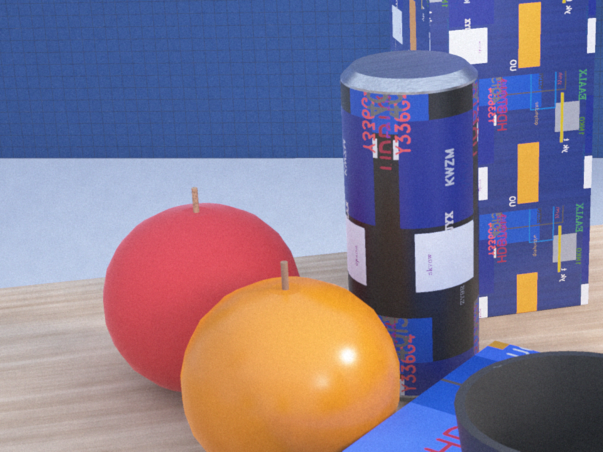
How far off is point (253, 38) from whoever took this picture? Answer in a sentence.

It's about 2793 mm away.

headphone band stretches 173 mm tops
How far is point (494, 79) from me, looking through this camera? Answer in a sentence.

It's roughly 583 mm from the lens.

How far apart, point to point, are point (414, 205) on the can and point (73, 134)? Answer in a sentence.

The distance is about 2474 mm.

